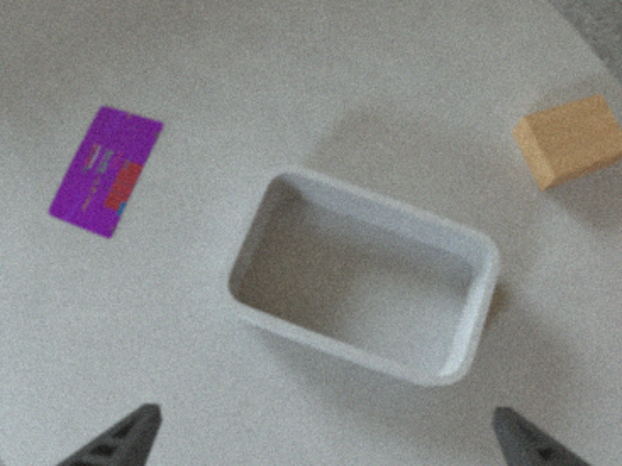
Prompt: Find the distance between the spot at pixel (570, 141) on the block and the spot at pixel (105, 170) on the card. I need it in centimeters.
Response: 30.5

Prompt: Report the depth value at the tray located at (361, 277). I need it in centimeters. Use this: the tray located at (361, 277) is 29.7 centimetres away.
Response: 29.7

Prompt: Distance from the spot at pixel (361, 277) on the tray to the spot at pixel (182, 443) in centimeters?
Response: 14.3

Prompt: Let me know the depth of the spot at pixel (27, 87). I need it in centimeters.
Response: 34.5

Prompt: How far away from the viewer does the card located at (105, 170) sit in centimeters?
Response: 32.2

